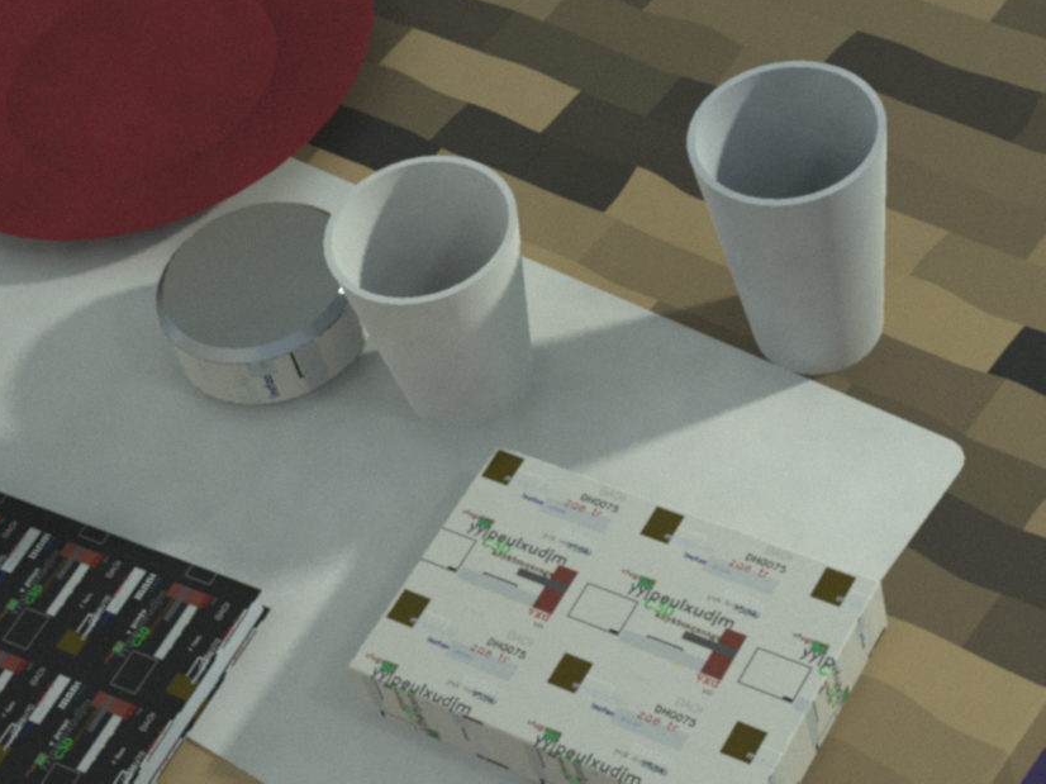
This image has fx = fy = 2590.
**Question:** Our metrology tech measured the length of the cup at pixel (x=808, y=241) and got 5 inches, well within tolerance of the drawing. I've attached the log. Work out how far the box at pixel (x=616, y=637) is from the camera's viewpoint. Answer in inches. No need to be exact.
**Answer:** 37 inches

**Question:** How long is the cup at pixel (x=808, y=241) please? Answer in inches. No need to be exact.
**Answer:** 5 inches

